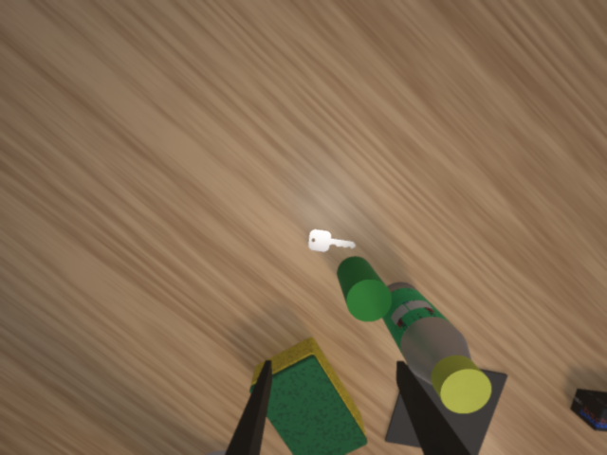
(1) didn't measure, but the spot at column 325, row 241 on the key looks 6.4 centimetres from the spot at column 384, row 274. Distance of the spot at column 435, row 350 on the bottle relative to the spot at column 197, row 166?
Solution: 24.3 centimetres.
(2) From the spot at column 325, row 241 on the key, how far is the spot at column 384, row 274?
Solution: 6.9 centimetres.
